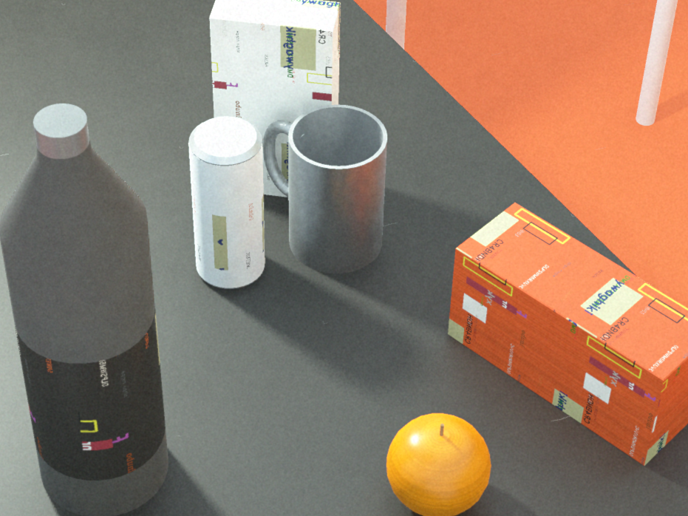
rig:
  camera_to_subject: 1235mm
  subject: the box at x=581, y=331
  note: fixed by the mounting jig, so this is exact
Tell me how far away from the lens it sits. 1235mm.
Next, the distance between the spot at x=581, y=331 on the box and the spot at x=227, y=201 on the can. Approx. 295mm.
